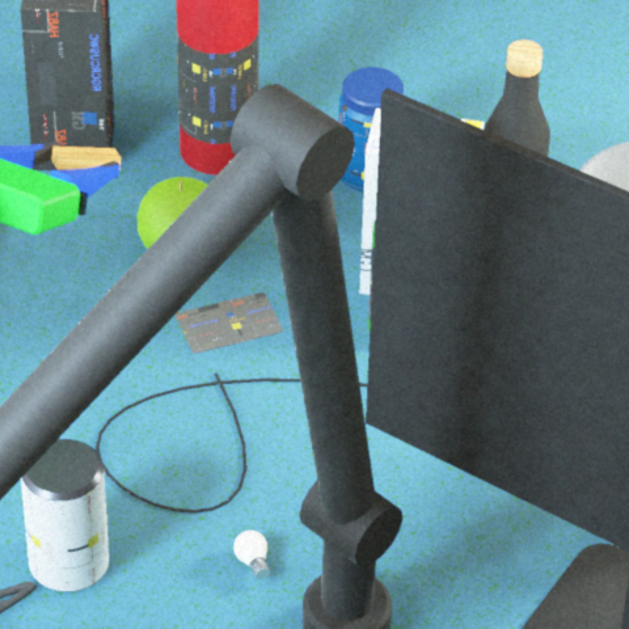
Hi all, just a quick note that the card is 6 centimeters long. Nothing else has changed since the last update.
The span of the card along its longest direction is 6 centimeters.
